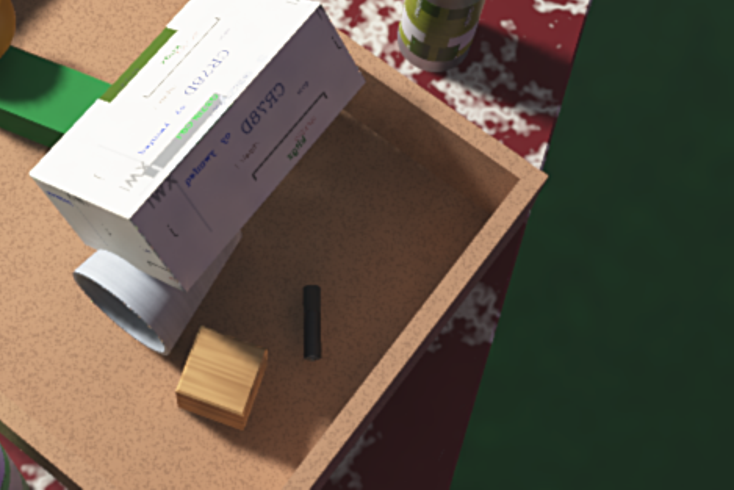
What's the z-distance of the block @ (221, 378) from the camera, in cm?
85.6
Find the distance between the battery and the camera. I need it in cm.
90
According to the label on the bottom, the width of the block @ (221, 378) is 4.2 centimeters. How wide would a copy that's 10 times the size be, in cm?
42
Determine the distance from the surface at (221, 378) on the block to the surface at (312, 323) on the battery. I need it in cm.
7.3
